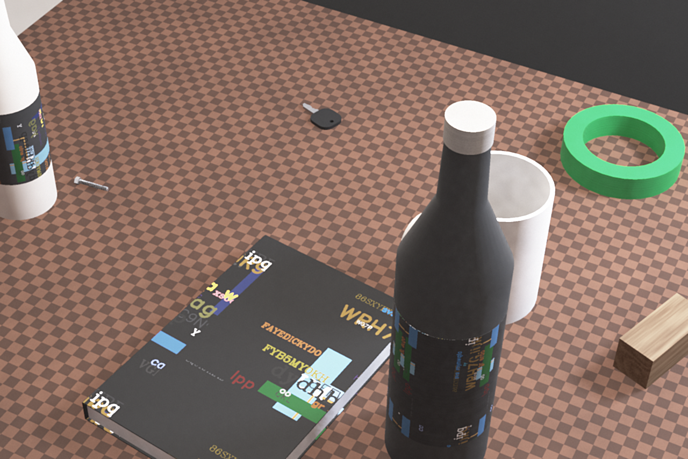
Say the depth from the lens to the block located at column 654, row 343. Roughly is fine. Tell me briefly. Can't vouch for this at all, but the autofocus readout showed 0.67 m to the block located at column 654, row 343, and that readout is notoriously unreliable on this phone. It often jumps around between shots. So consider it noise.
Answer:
I'd estimate 0.98 m.
